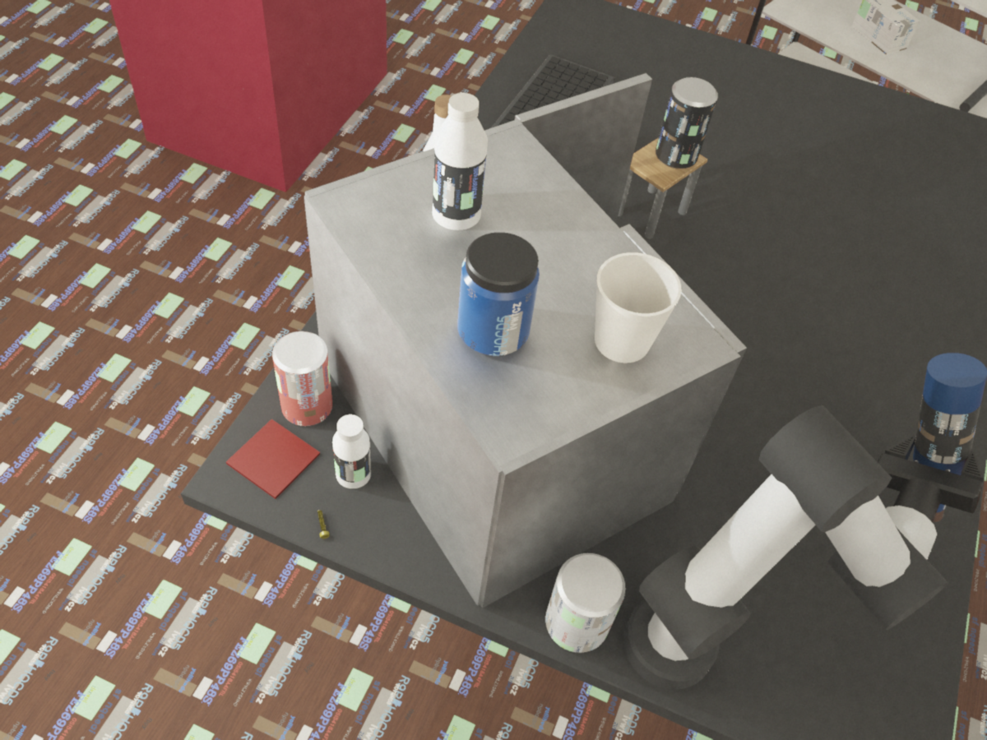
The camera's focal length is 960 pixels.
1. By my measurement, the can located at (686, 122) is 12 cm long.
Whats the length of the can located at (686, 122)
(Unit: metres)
0.12 meters
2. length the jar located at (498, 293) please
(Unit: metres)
0.109 meters
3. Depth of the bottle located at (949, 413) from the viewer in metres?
0.951 meters
